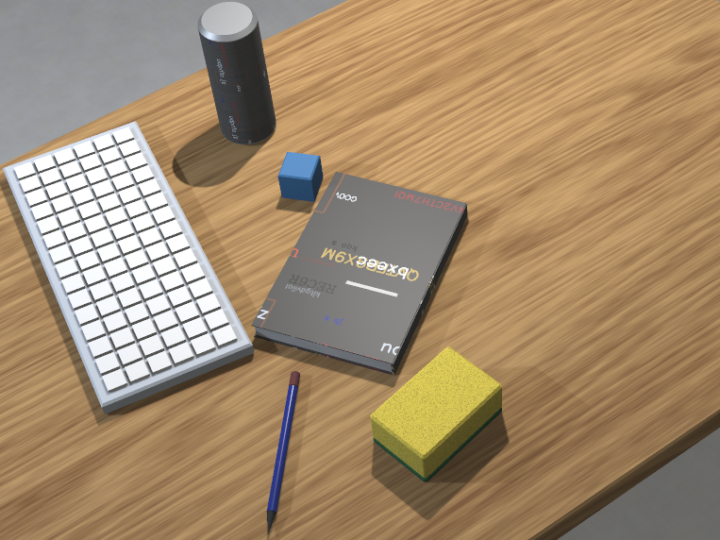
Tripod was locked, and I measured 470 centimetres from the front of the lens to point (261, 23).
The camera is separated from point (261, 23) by 470 centimetres.
